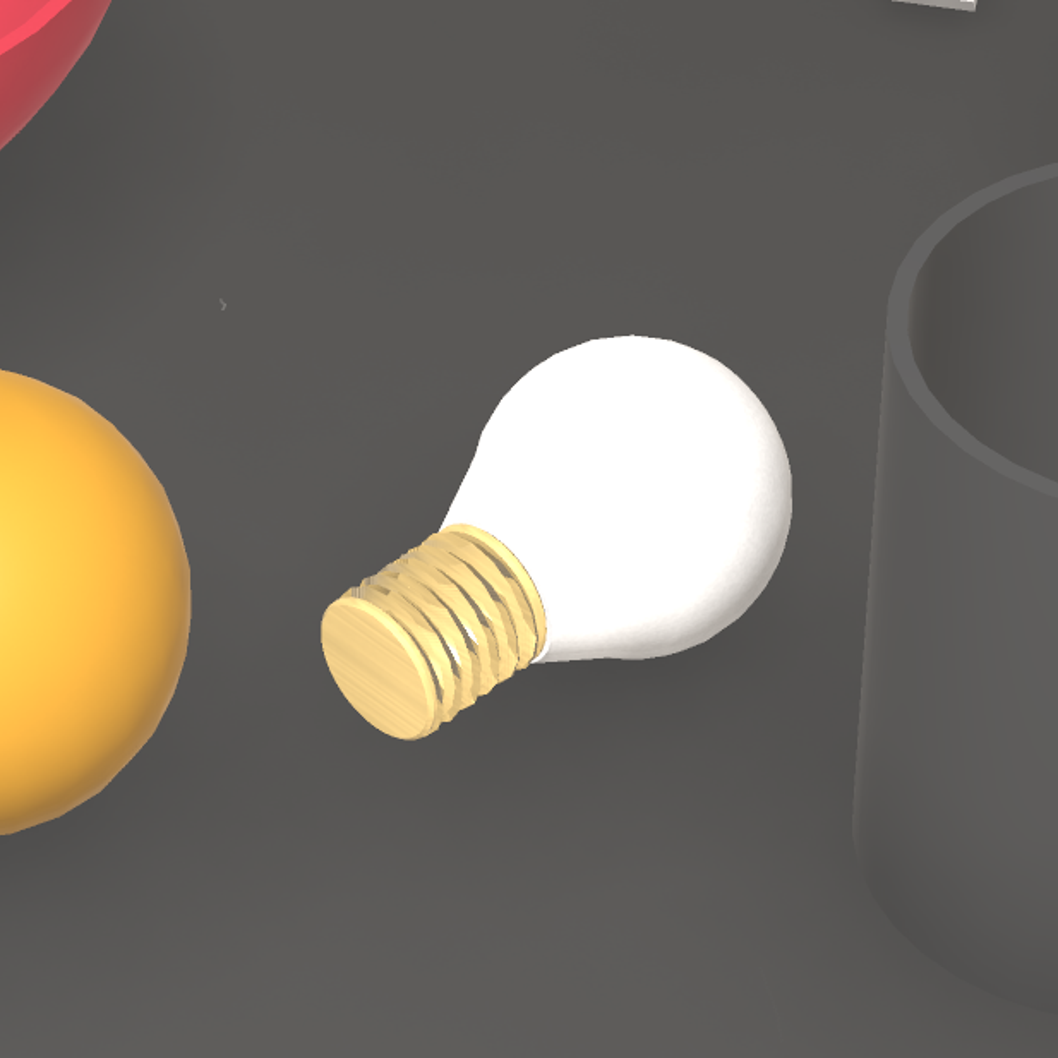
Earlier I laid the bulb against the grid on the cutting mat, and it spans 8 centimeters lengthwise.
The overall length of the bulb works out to 8 centimeters.
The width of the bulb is 5 centimeters.
